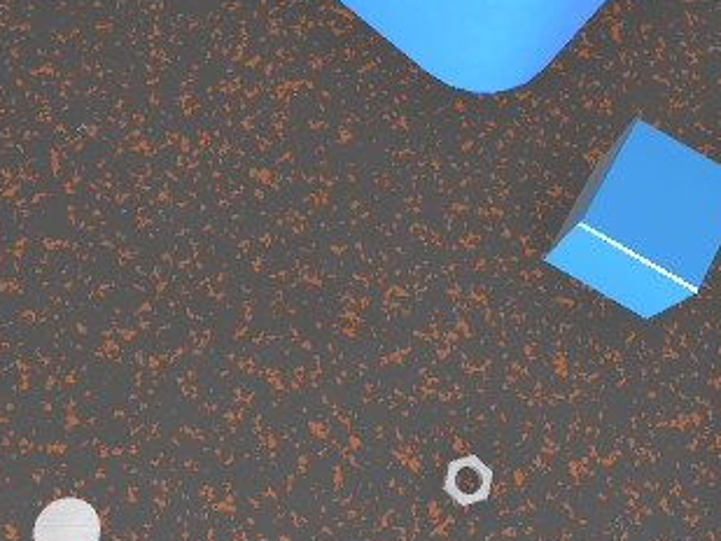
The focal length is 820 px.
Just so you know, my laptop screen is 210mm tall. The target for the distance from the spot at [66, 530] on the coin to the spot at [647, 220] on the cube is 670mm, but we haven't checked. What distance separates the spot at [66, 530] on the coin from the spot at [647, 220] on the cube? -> 230mm
